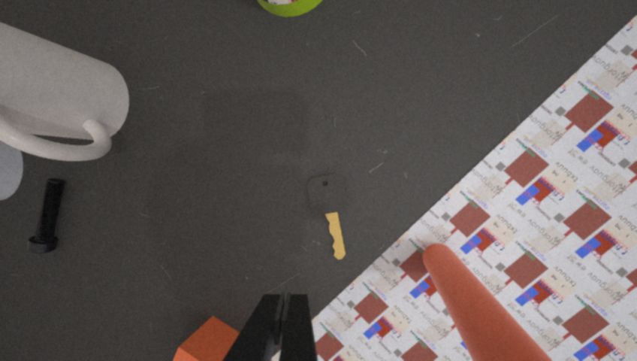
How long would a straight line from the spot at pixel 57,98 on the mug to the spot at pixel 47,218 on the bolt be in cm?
11.9 centimeters.
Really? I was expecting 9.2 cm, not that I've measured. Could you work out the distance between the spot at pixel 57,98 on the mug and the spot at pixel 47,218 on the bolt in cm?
11.9 centimeters.
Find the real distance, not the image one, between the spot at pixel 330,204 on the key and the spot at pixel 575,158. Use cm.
87.2 centimeters.
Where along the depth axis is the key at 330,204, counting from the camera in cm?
18.6 centimeters.
